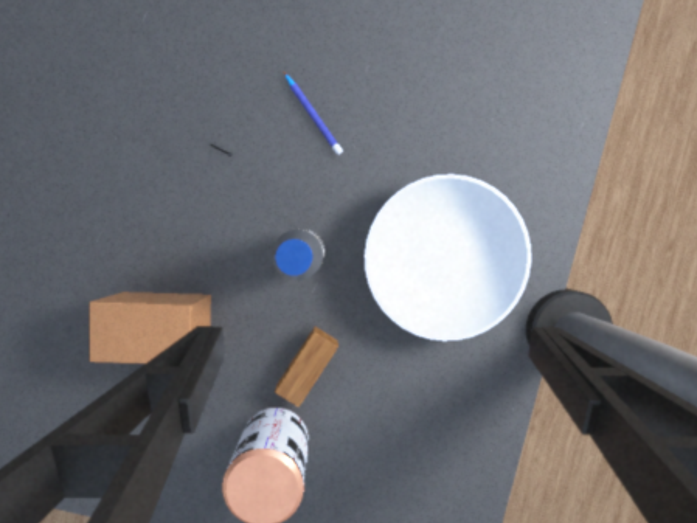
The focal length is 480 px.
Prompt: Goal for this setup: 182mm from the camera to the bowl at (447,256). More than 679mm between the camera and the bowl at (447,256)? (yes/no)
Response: No

